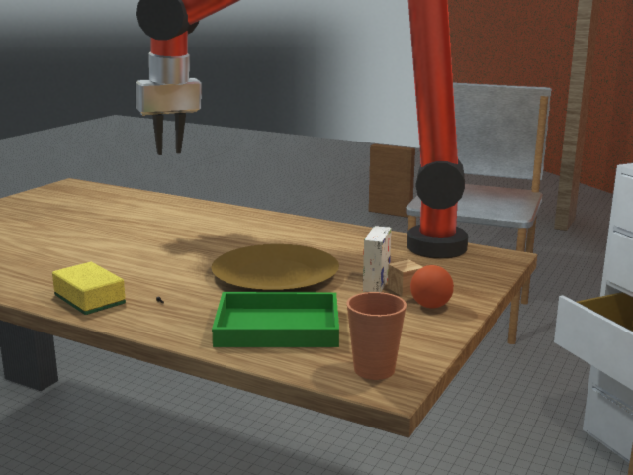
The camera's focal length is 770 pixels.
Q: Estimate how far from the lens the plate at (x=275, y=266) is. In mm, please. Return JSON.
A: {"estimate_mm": 1366}
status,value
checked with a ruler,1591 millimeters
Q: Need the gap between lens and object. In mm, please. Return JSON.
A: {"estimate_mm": 1591}
